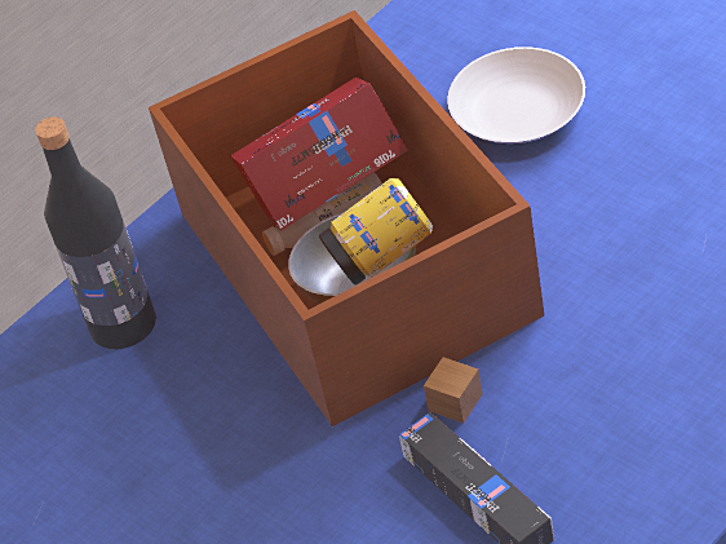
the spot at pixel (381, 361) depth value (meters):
2.08
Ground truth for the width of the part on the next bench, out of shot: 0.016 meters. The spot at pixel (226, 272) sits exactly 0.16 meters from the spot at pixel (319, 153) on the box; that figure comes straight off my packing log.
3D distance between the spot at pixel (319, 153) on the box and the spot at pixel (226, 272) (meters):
0.16
